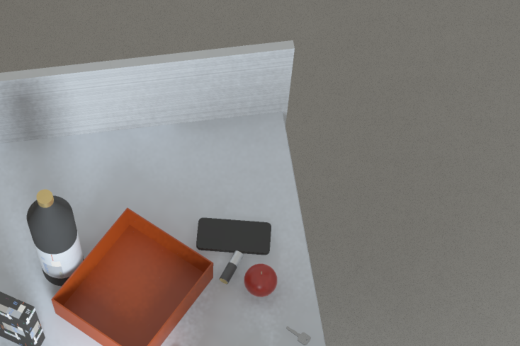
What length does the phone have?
0.15 m
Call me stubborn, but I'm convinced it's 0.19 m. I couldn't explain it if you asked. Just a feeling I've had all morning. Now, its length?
0.15 m
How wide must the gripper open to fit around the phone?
0.07 m
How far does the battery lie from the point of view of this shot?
2.36 m
